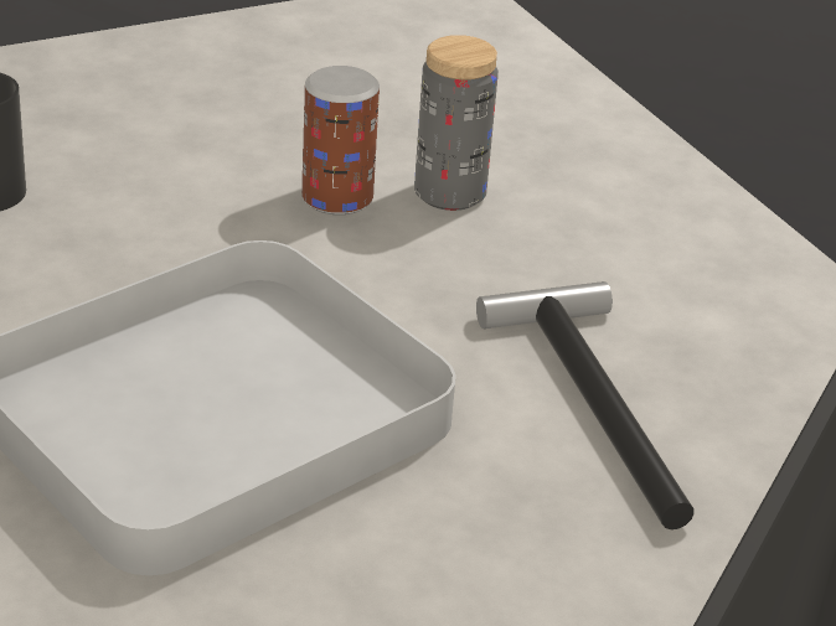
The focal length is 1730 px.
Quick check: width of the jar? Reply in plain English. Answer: The jar has a width of 0.06 meters.
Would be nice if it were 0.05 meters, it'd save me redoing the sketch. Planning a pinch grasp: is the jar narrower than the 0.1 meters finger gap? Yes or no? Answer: Yes
